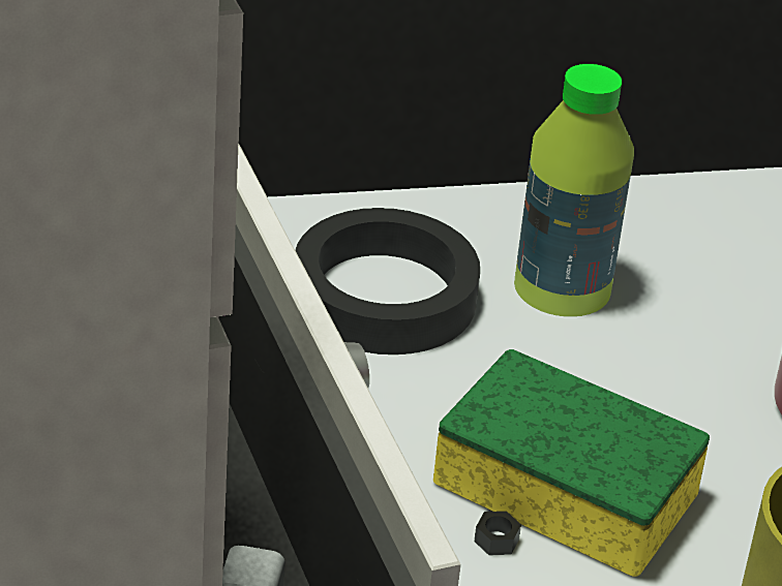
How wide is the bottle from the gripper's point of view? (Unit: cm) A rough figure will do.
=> 5 centimetres
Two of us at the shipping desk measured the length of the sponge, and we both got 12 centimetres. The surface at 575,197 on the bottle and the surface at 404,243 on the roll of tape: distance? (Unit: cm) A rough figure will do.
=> 12 centimetres
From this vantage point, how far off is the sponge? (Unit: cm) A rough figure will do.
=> 95 centimetres
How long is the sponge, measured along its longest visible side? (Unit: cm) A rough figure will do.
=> 12 centimetres
